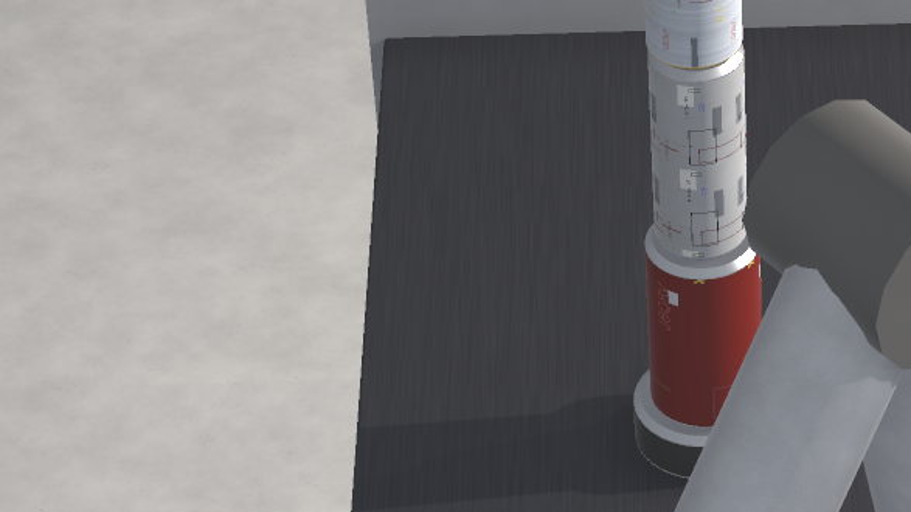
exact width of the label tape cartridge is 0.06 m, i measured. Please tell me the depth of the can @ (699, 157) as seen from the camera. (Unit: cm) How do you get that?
True size: about 5.2 cm
Edge pixels: (653, 154), (746, 151)
Size in the image = sqrt((746 - 653)^2 + (154 - 151)^2) = 93 px
Focal length: about 4080 px
Distance = focal length * true size / size in the image = 4080 * 5.2 / 93 = 228.1 cm
